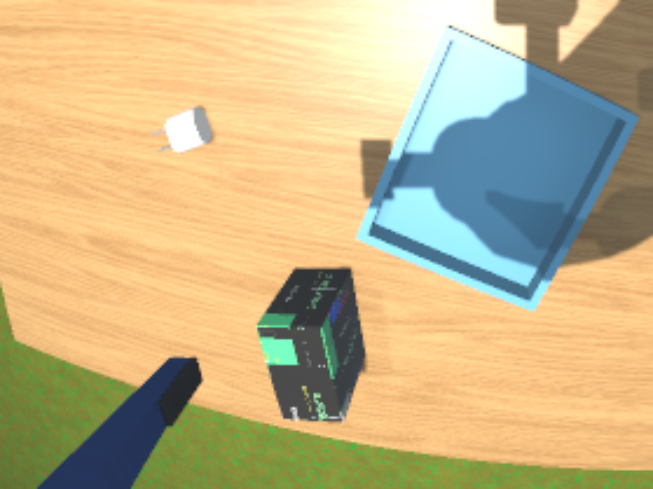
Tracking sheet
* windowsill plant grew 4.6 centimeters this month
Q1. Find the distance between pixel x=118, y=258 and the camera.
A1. 46.9 centimeters

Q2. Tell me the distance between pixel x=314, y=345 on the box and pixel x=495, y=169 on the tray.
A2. 16.3 centimeters

